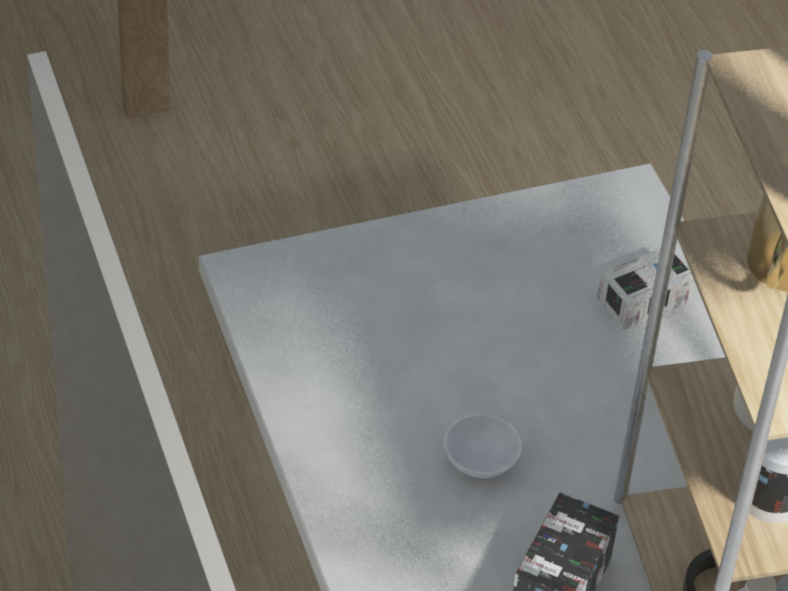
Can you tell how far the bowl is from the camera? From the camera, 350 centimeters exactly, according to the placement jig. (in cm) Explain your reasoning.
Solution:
Depth ≈ 350.0 cm, as given
No estimate is needed, so the answer is 350.0 cm.
